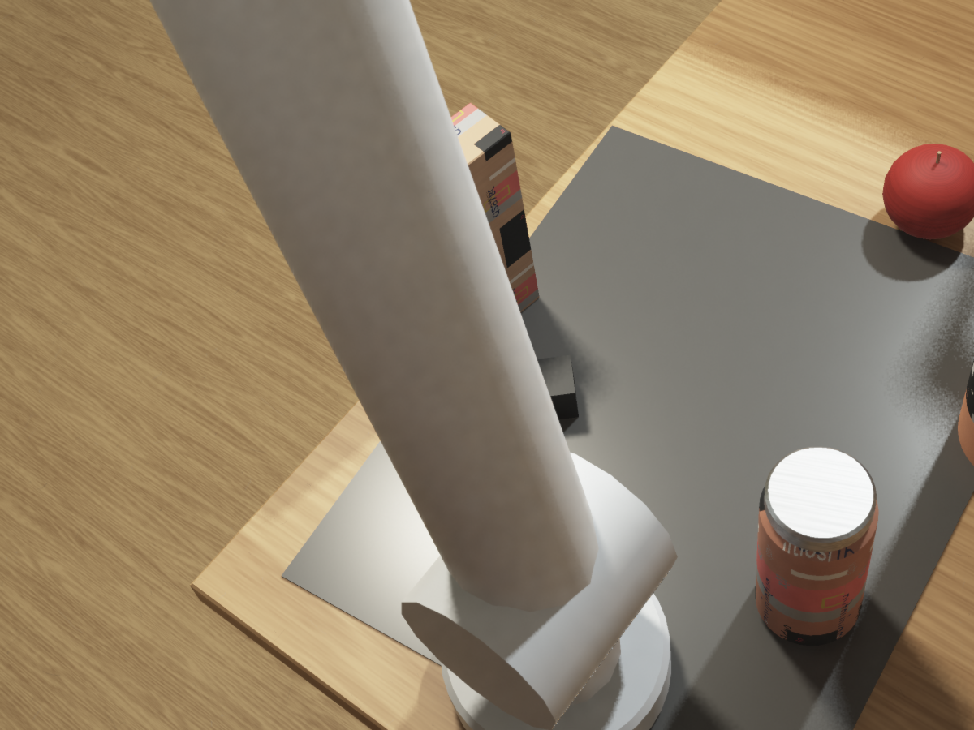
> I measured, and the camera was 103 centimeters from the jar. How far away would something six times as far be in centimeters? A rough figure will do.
618
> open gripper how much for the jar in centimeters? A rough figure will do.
8
